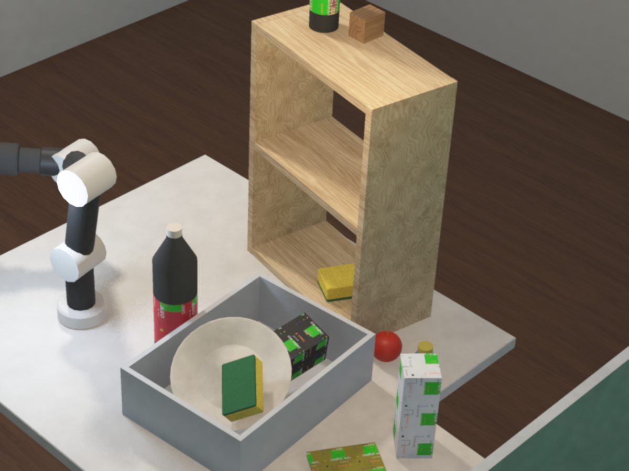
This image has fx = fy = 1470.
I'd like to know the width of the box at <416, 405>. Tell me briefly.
Around 8 cm, I'd say.
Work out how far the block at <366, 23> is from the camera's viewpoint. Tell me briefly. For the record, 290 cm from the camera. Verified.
290 cm, going by the figure you gave.
